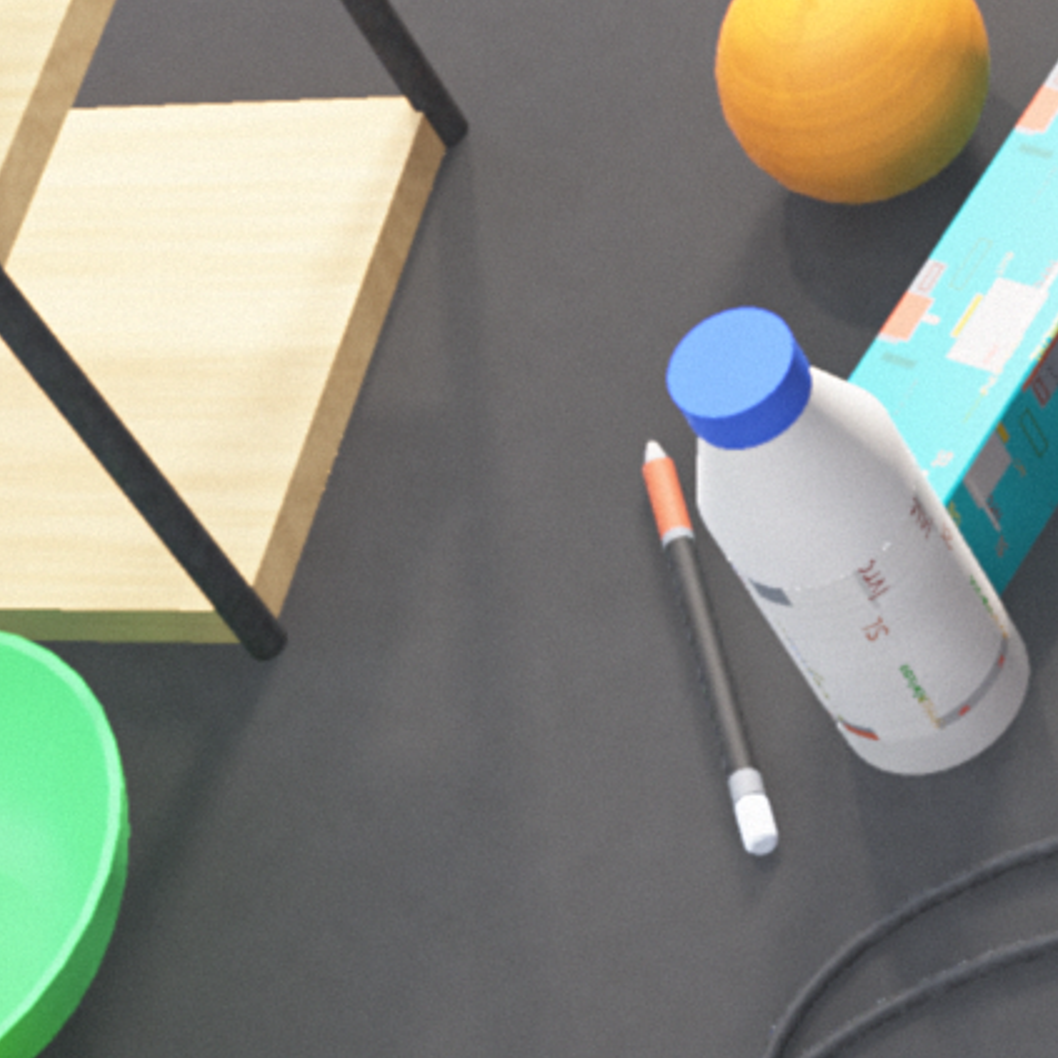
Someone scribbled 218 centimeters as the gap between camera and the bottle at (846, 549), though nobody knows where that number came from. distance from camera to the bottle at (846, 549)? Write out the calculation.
Real size ≈ 4.7 cm
Opposite edges: (753, 594), (926, 483)
Size in pixels = √((926 - 753)² + (594 - 483)²) = 206 px
Focal length ≈ 5250 px
Distance from the camera = focal length · real size / size in pixels = 5250 · 4.7 / 206 = 119.8 cm
